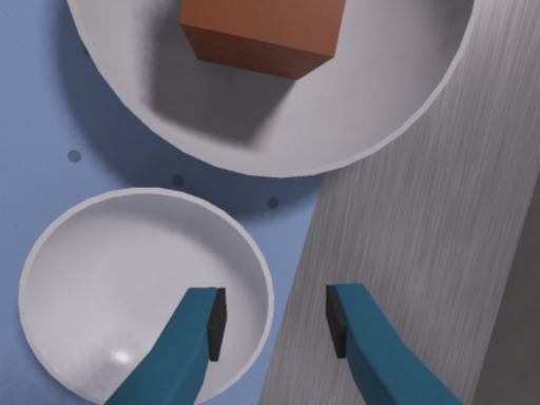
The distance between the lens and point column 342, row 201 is 22 centimetres.
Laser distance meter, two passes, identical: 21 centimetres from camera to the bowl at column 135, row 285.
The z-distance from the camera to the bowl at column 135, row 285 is 21 centimetres.
